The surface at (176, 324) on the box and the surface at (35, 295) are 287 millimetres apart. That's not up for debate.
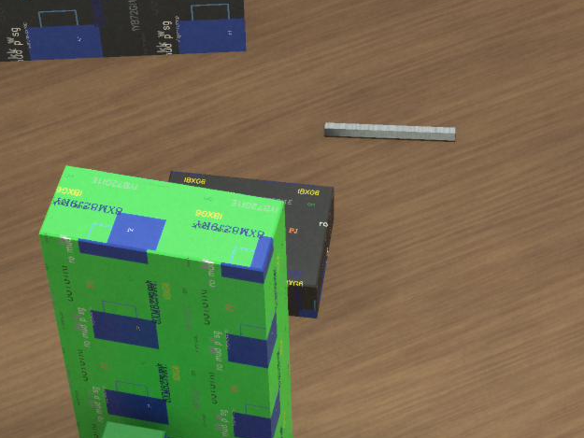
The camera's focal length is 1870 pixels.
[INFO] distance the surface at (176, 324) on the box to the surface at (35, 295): 287 millimetres
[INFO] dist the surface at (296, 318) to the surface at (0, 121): 306 millimetres
